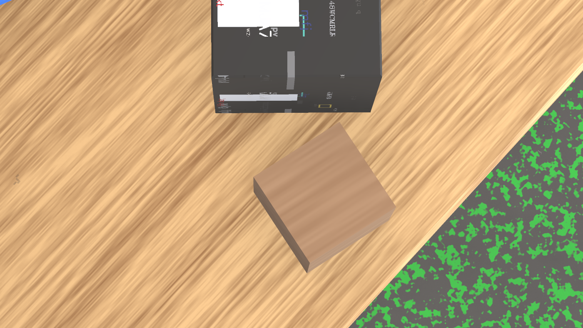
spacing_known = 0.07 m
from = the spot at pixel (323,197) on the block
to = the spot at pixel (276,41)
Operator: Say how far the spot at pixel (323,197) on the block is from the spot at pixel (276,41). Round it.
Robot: 0.07 m
